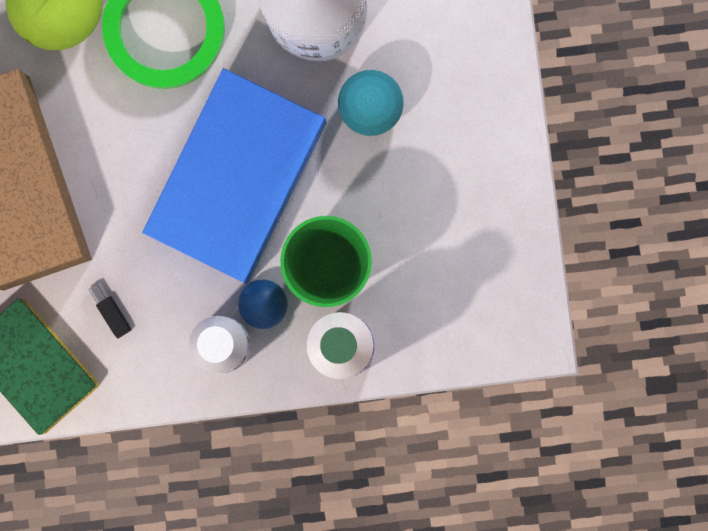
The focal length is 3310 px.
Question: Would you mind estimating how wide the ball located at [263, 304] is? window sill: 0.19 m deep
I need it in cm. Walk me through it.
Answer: Depth ≈ 283.3 cm
Edges: (238, 304), (287, 304)
Apparent size = 287 - 238 = 49 px
True size = depth × apparent size / focal length = 283.3 × 49 / 3310 = 4.2 cm
